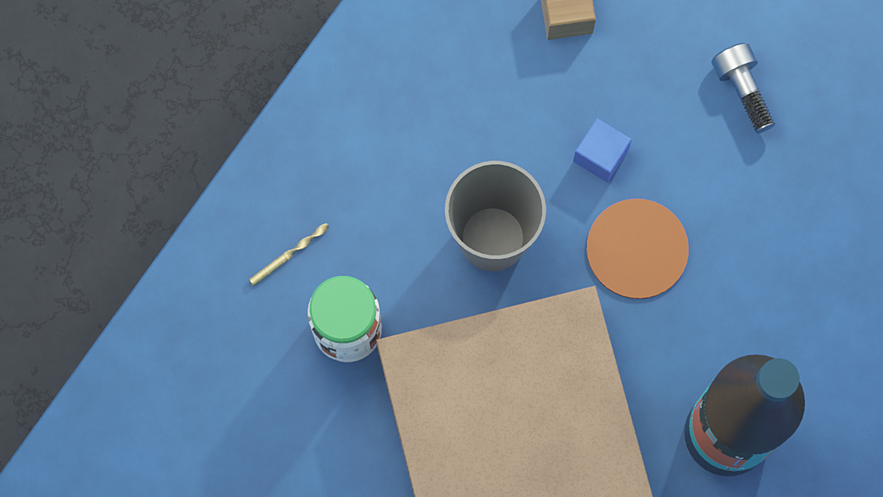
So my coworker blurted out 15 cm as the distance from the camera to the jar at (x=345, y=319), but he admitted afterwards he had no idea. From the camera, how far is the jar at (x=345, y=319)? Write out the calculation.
Physical size ~ 5.9 cm
Endpoints: (310, 325), (379, 312)
Size in pixels = sqrt((379 - 310)**2 + (325 - 312)**2) = 70 px
Focal length ~ 2130 px
Distance from the camera = focal length * physical size / size in pixels = 2130 * 5.9 / 70 = 179.5 cm
